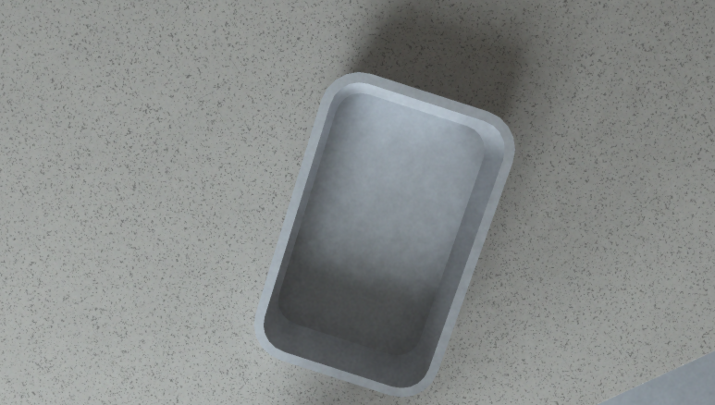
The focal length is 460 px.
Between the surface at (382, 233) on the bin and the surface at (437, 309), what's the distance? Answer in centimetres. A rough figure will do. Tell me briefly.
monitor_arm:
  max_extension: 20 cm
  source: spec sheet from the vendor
Somewhere around 7 cm.
